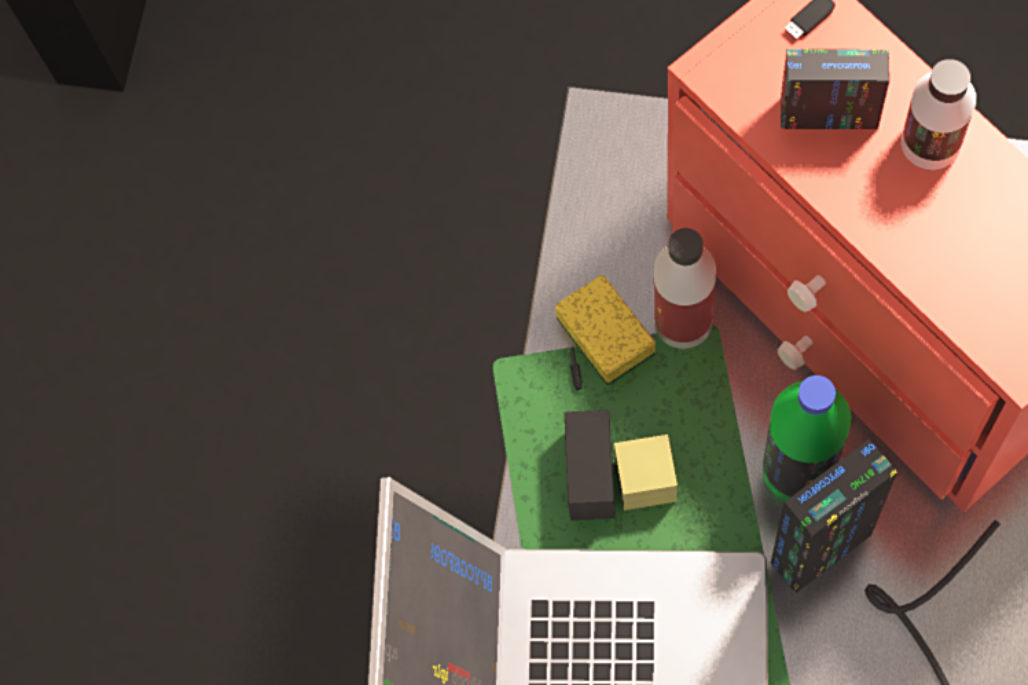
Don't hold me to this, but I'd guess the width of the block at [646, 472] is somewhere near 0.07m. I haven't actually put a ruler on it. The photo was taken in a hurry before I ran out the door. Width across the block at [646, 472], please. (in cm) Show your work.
Depth ≈ 160.5 cm
Opposite edges: (618, 477), (672, 468)
Apparent size = √((672 − 618)² + (477 − 468)²) = 55 px
Focal length ≈ 1780 px
True size = depth × apparent size ÷ focal length = 160.5 × 55 ÷ 1780 = 5.0 cm
